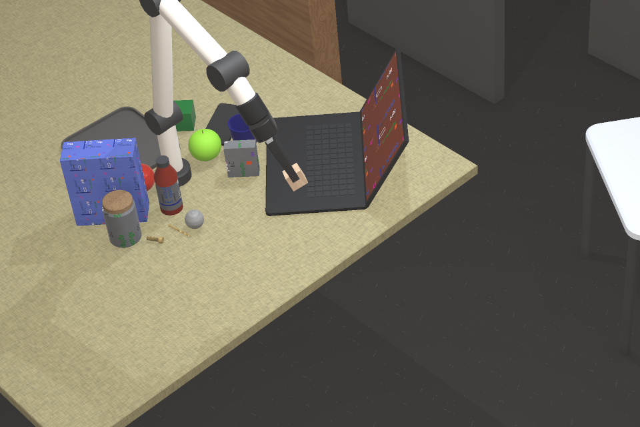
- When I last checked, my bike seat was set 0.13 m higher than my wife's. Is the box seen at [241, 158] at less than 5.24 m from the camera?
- yes
